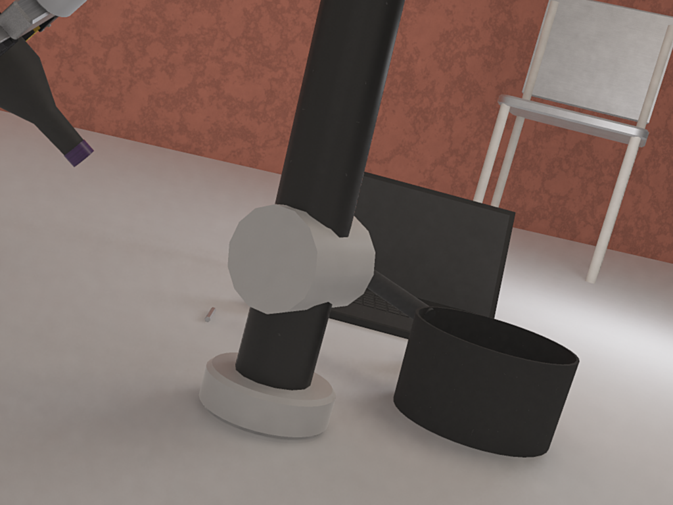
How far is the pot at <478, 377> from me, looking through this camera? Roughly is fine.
It's about 31 inches away.

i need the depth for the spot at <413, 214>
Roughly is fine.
About 56 inches from the camera.

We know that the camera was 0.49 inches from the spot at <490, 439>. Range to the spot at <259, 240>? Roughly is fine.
I'd estimate 27 inches.

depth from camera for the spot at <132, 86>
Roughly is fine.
Approximately 120 inches.

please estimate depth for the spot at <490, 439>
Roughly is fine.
About 32 inches, going by the photo. Is 0.49 inches a typo?

